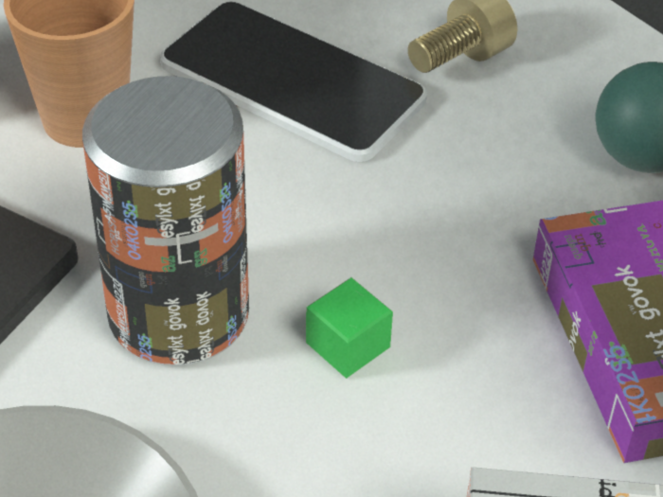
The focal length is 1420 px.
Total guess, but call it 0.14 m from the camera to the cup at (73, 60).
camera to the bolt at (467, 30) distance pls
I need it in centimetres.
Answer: approx. 77.3cm
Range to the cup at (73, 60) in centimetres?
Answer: approx. 68.8cm
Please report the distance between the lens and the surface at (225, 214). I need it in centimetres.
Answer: approx. 58.6cm
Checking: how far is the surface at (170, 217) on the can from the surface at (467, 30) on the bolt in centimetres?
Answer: approx. 26.9cm
